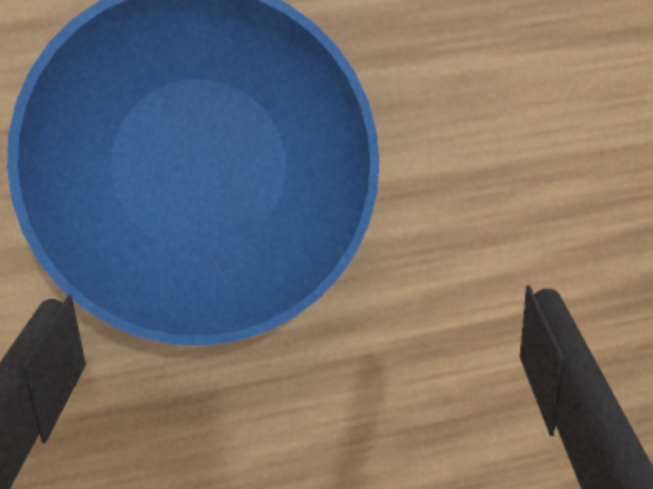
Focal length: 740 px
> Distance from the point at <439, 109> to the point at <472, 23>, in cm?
3.3 cm
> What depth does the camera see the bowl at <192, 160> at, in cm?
25.1 cm from the camera.
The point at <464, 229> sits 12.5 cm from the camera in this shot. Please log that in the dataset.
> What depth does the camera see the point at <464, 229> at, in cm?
It's 12.5 cm.
